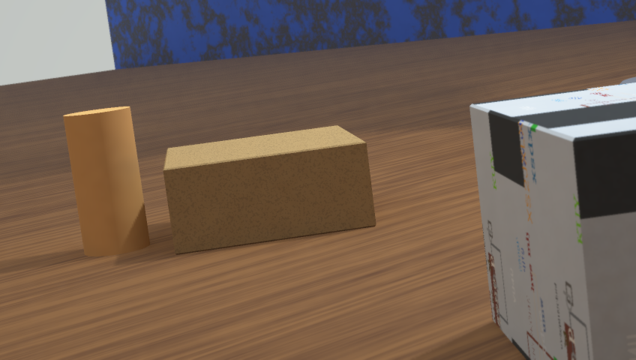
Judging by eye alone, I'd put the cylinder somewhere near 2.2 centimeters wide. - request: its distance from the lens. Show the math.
Actual size ≈ 3.6 cm
Edge pixels: (74, 186), (140, 176)
Apparent size = √((140 - 74)² + (186 - 176)²) = 67 px
Focal length ≈ 1160 px
Distance from the camera = focal length × actual size / apparent size = 1160 × 3.6 / 67 = 62.3 cm
